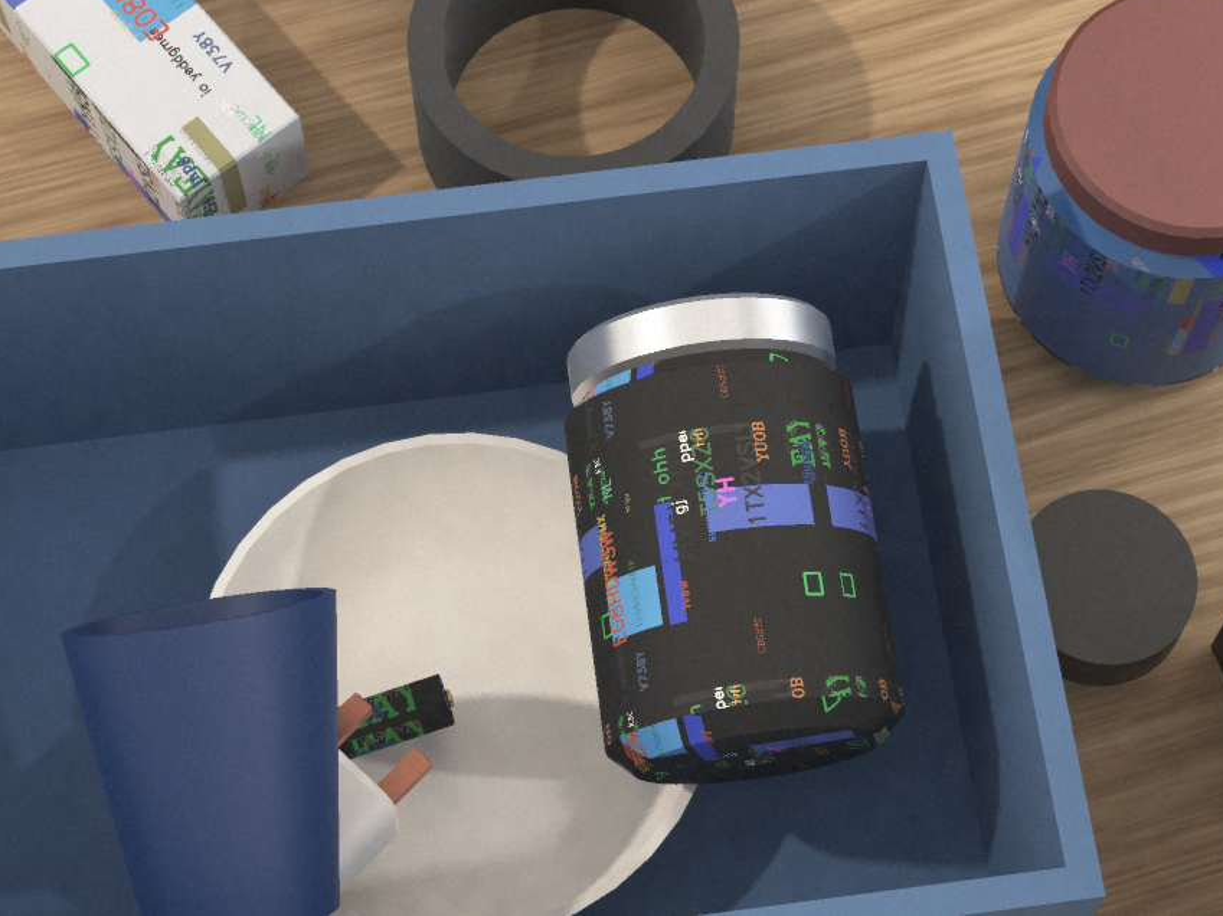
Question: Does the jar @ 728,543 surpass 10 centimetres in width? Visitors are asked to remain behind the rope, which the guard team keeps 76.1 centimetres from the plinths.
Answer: Nope

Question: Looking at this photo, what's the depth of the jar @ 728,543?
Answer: 73.2 centimetres

